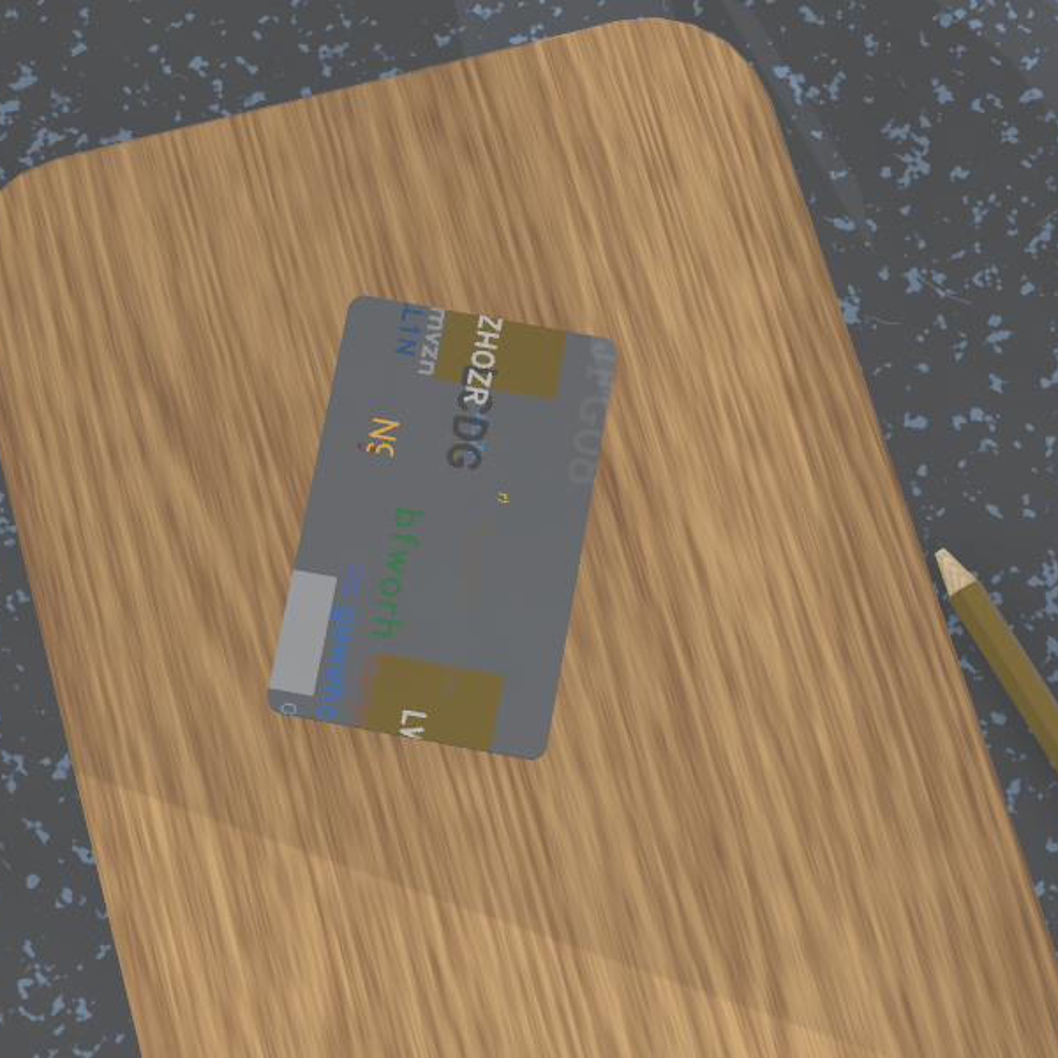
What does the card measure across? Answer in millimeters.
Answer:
54 millimeters.
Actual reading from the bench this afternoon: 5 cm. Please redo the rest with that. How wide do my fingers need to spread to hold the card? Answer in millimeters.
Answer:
50 millimeters.
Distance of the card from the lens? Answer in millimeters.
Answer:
474 millimeters.
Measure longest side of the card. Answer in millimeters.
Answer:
80 millimeters.
